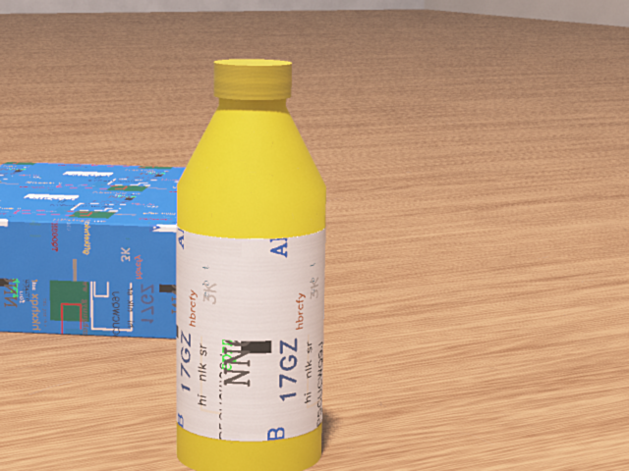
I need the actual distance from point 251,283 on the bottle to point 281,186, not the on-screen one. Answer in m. 0.038 metres.
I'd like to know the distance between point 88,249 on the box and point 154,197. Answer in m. 0.085 metres.
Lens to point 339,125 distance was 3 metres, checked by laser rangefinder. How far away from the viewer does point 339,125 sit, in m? 3 metres.
